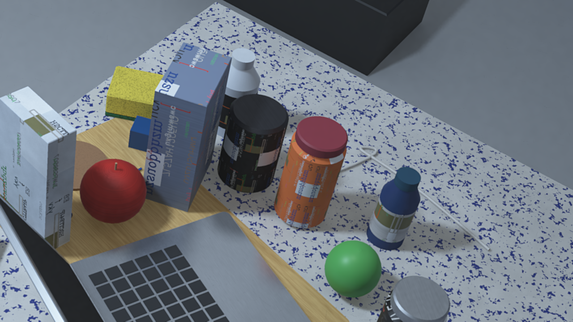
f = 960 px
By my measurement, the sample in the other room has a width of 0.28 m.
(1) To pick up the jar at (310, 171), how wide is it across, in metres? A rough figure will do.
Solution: 0.07
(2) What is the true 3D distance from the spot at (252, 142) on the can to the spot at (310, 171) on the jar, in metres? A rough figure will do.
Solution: 0.09
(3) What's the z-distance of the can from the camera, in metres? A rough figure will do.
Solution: 1.16
